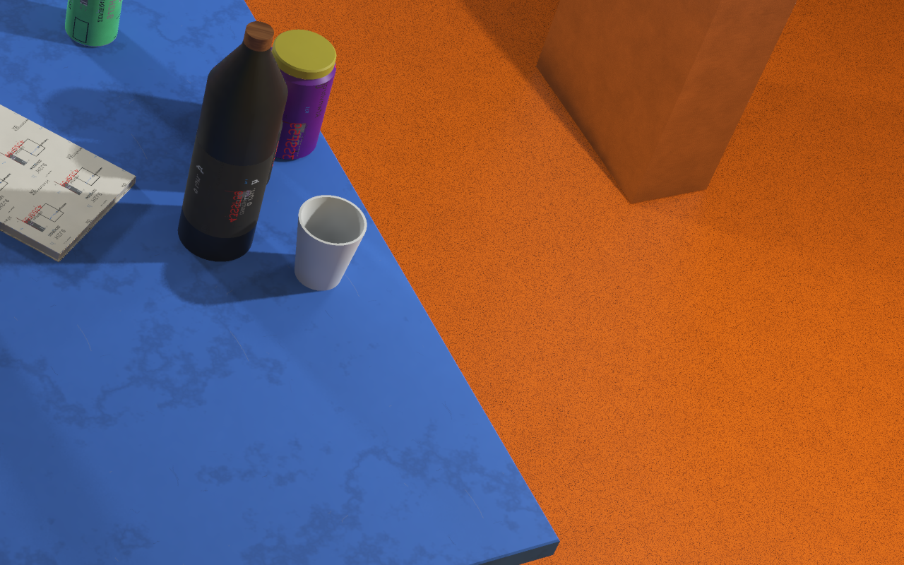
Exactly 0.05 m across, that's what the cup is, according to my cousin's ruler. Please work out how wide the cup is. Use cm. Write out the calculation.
Physical span ≈ 5.0 cm (as stated)
There's nothing to calculate: the width is 5.0 cm.
